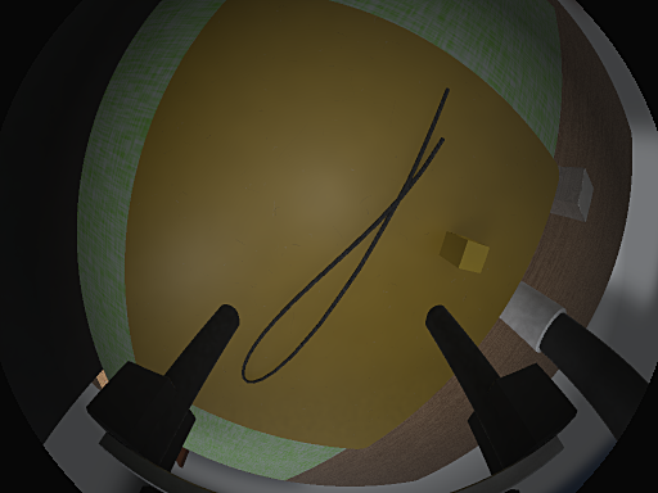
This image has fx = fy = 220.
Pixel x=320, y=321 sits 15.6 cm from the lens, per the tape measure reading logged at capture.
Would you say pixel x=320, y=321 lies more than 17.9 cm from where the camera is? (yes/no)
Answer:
No.
